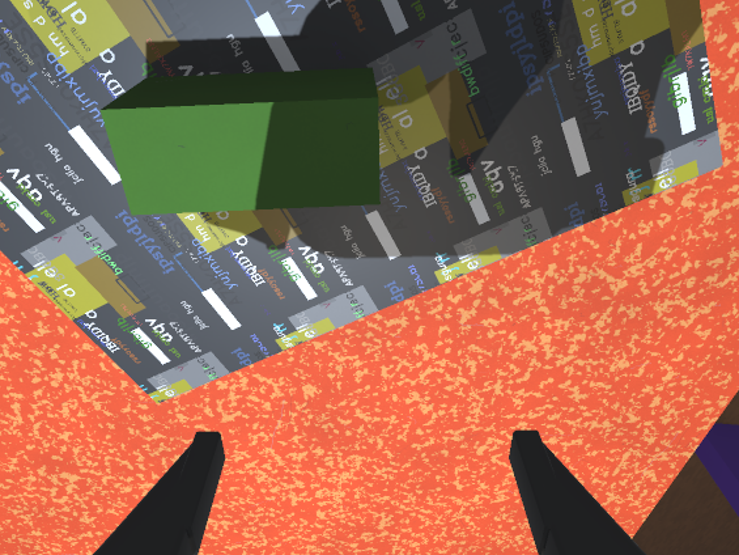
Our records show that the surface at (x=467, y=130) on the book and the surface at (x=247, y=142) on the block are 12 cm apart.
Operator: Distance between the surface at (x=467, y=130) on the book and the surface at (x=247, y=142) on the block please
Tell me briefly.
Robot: I'll go with the given 12 cm.
